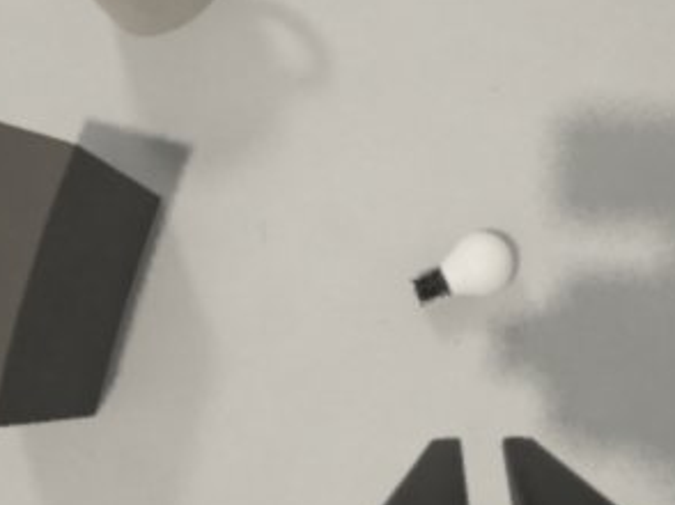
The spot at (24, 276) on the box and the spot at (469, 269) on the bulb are 7 inches apart.
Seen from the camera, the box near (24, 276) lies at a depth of 8 inches.
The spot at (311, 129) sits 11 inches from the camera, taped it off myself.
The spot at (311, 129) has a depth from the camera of 11 inches.
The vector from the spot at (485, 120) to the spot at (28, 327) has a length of 8 inches.
